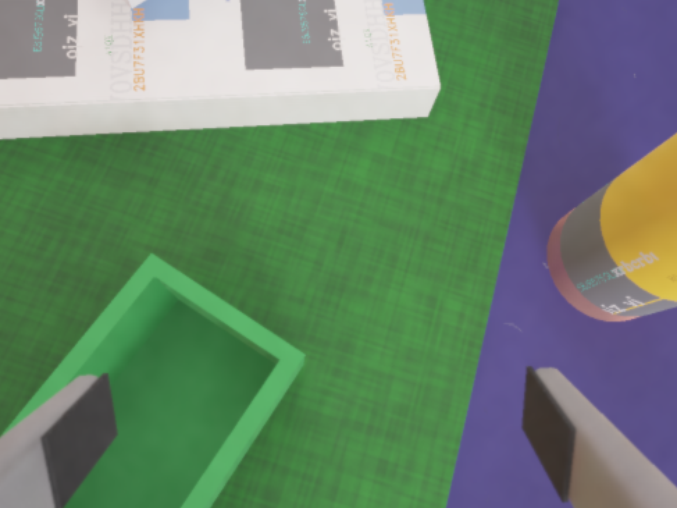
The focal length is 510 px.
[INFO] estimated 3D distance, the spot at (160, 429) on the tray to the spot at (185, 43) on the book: 0.187 m
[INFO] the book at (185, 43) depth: 0.26 m
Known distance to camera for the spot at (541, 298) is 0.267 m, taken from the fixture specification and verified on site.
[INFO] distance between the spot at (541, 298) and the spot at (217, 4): 0.23 m
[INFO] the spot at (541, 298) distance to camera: 0.267 m
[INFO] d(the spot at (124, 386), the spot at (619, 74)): 0.334 m
